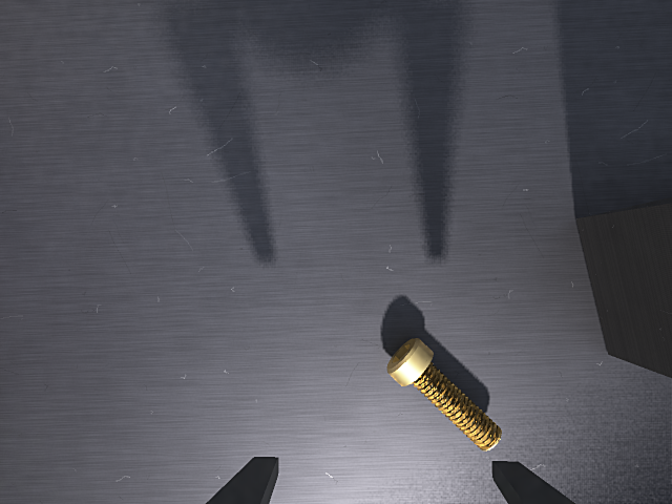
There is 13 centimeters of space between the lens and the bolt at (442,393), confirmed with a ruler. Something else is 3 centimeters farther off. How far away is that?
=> That would be 16 centimeters.
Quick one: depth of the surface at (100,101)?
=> 14.4 centimeters from the camera.
